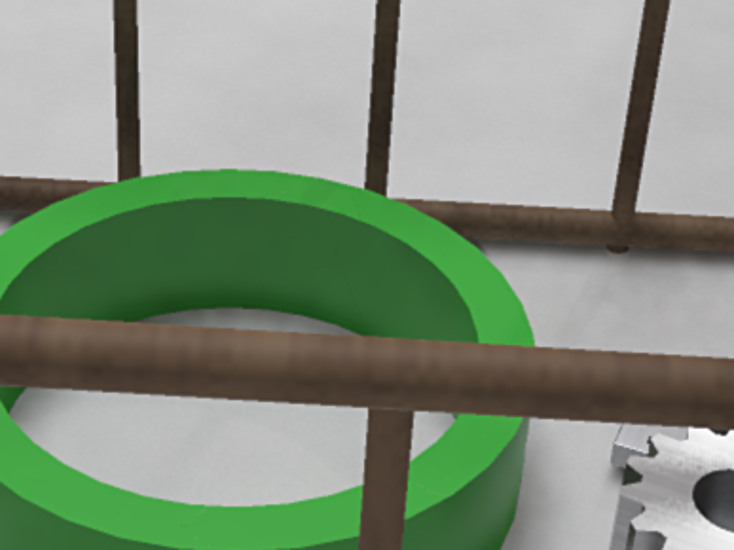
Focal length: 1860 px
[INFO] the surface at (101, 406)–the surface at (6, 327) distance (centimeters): 14.2
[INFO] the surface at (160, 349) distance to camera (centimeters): 16.7
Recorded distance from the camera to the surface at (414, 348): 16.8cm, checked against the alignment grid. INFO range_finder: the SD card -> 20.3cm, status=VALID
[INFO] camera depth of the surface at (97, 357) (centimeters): 16.6
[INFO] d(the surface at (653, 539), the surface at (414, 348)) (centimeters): 10.4
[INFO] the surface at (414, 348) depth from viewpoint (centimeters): 16.8
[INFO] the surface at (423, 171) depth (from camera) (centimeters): 37
